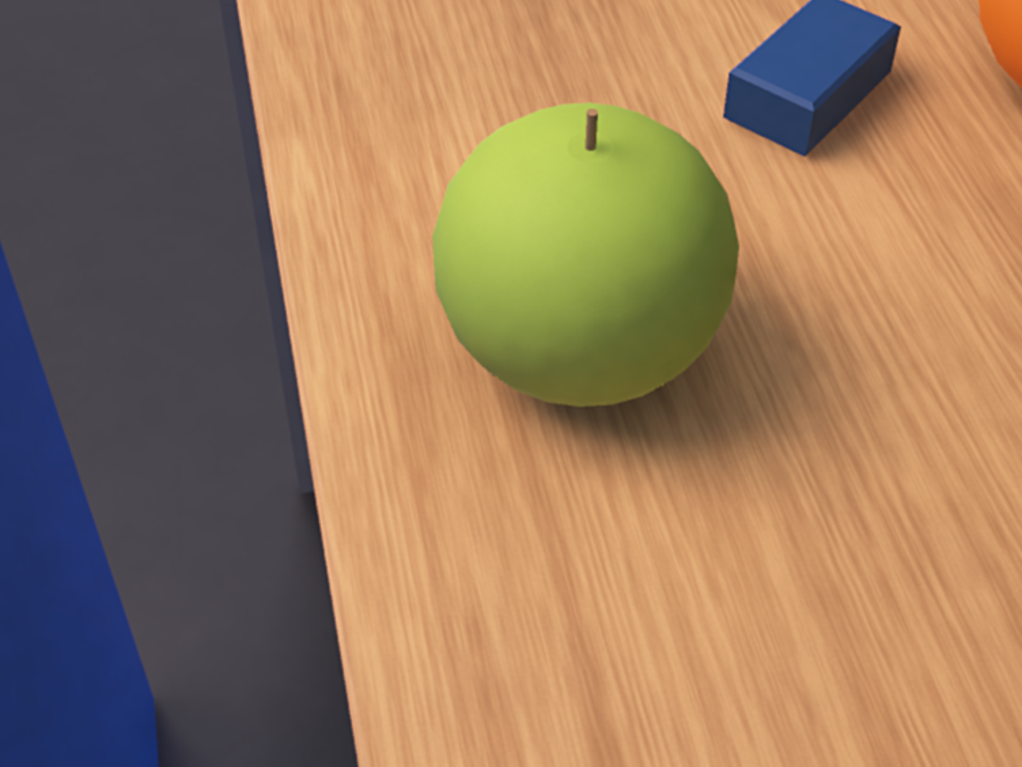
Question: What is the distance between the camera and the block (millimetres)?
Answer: 443

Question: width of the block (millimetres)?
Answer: 32

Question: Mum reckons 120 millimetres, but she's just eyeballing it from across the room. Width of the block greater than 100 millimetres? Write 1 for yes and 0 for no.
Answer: 0

